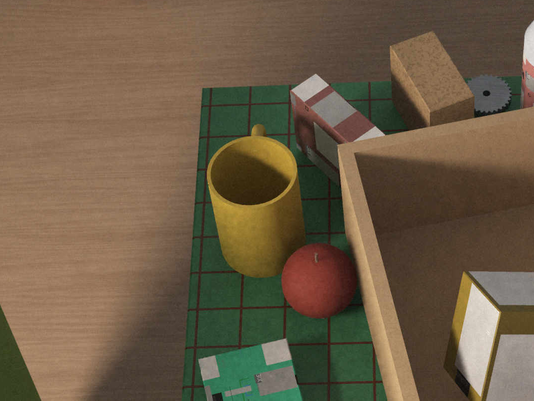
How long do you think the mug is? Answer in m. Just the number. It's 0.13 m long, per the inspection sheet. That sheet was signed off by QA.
0.13
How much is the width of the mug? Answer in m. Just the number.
0.08
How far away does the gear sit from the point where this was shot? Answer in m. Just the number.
1.49
